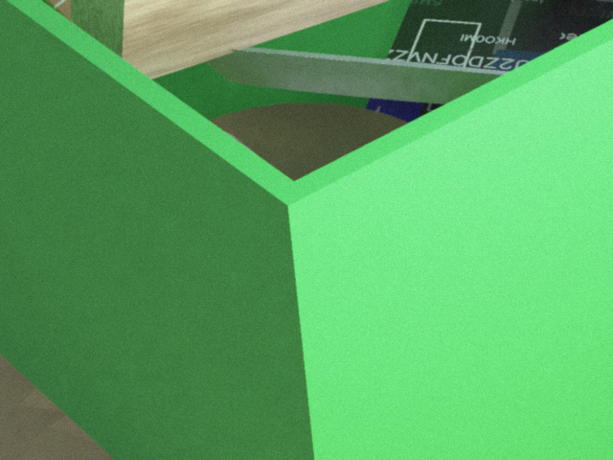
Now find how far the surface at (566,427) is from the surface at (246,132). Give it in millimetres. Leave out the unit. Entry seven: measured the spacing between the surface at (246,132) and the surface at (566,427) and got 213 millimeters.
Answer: 213
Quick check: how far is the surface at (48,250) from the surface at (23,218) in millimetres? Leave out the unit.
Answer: 15
